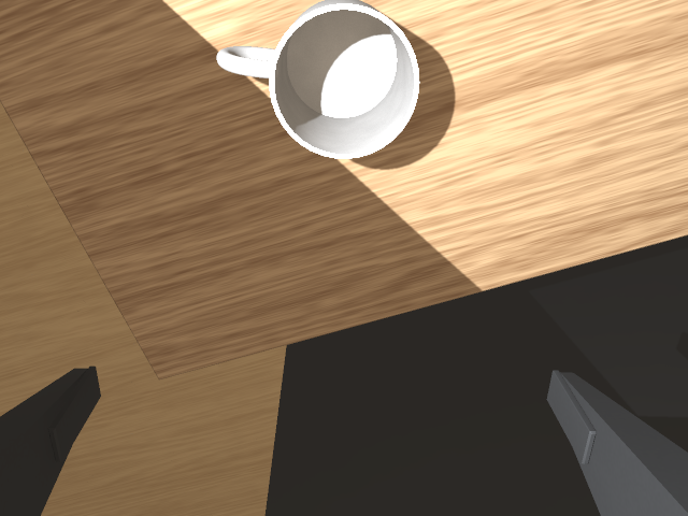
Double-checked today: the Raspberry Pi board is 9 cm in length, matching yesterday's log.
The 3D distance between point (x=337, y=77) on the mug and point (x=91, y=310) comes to 109.5 cm.
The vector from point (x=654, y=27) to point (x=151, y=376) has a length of 129.1 cm.
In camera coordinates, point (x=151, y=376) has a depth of 139.9 cm.
